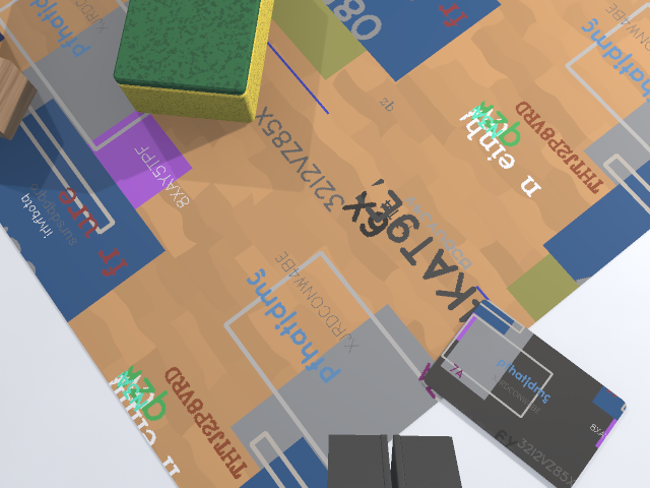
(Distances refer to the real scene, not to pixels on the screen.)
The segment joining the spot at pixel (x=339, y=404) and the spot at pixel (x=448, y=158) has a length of 14.4 cm.
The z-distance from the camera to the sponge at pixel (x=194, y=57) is 37.7 cm.
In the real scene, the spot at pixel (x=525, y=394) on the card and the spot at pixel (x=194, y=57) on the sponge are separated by 23.8 cm, point to point.
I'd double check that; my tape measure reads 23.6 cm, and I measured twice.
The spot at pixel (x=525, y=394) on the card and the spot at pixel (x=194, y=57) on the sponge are 23.6 cm apart.
